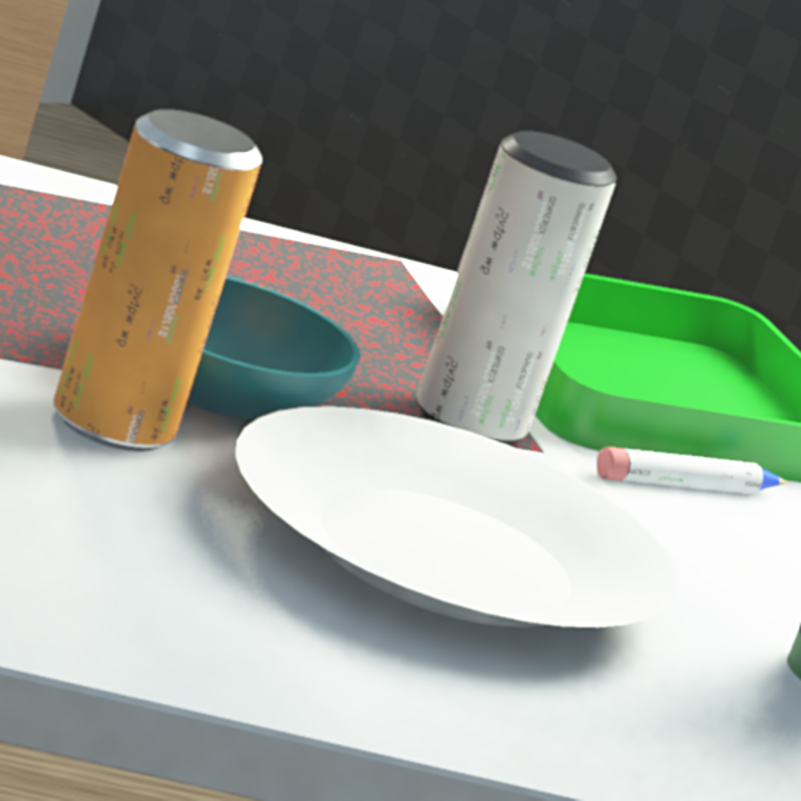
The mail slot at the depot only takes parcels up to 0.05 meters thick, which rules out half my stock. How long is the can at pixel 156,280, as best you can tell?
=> It measures roughly 0.14 meters.
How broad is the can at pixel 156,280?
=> Roughly 0.05 meters.
